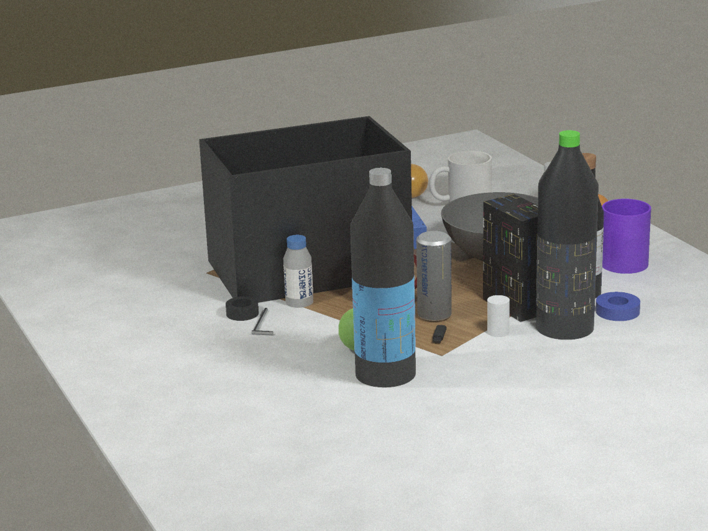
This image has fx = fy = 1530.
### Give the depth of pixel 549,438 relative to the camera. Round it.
Seen from the camera, pixel 549,438 lies at a depth of 2 m.

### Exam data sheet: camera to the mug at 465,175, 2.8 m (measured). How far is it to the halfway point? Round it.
That would be 1.4 m.

